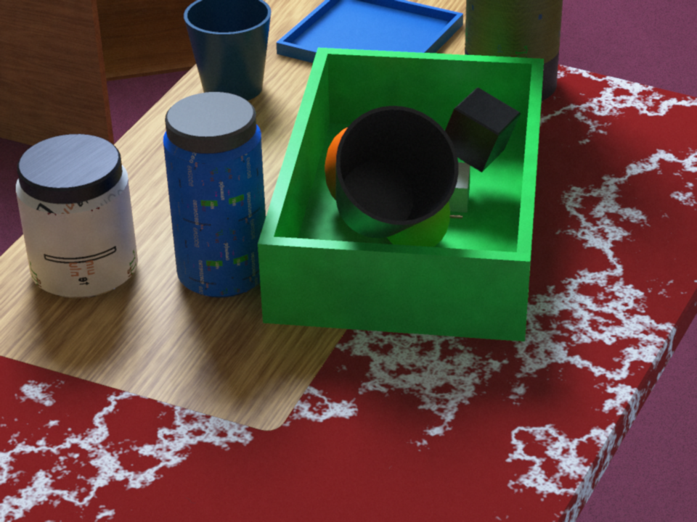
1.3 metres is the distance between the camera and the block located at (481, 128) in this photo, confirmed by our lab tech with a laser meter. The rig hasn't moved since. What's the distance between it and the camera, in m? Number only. 1.3
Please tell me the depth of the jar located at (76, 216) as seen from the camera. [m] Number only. 1.196
